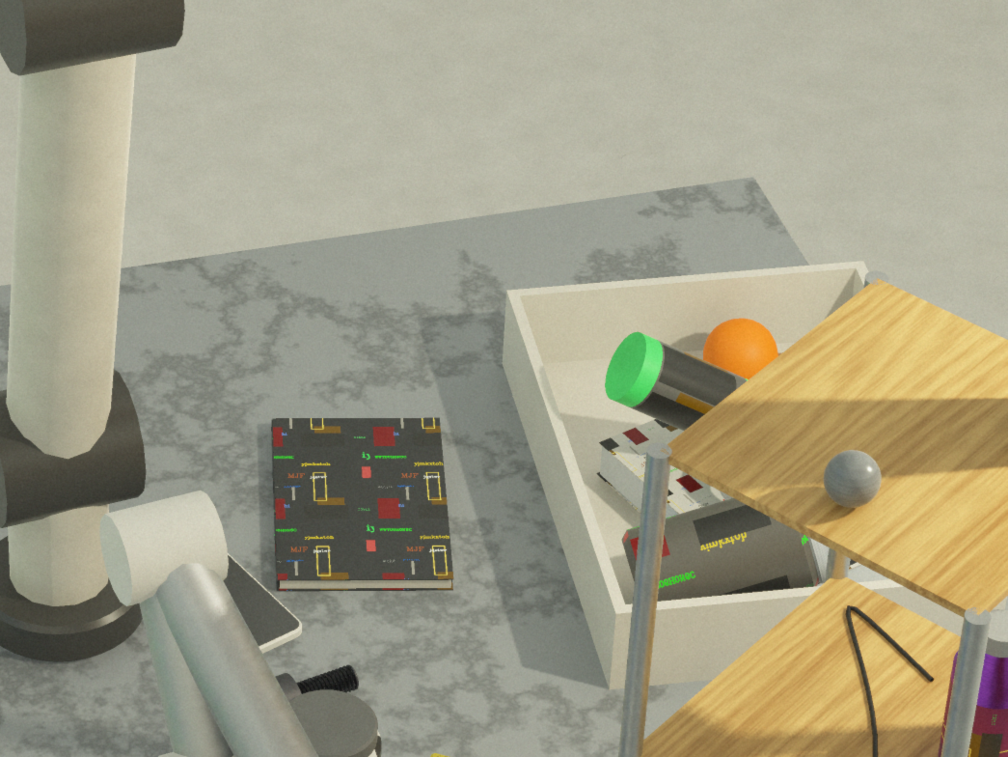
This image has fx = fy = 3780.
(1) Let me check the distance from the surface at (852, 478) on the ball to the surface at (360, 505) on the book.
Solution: I get 0.82 m.
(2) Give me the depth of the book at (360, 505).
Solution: The book at (360, 505) sits about 2.95 m away.
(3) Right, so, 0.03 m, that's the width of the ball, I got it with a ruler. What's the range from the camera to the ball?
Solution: The depth is 2 m.
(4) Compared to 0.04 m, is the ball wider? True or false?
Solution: False
